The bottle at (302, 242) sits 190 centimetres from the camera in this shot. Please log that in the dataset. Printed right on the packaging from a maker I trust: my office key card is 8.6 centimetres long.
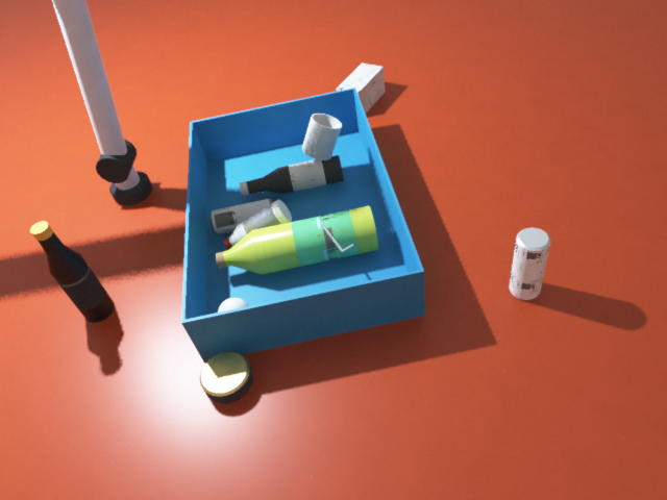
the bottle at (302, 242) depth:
190 centimetres
